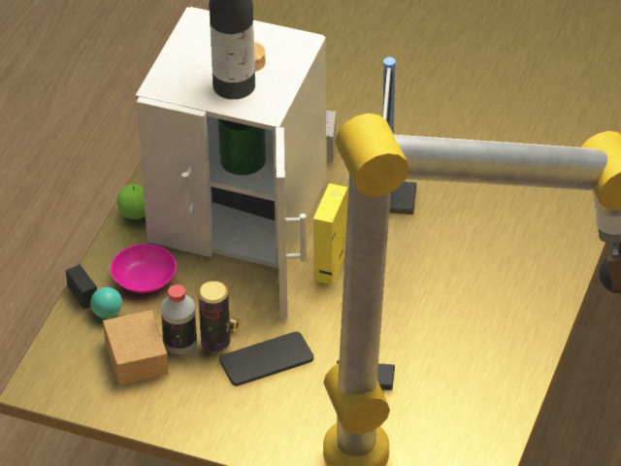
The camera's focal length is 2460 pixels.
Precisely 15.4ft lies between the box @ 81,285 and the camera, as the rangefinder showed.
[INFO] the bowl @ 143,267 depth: 15.7ft
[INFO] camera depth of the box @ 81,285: 15.4ft
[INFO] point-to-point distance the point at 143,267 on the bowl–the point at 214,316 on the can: 0.9ft
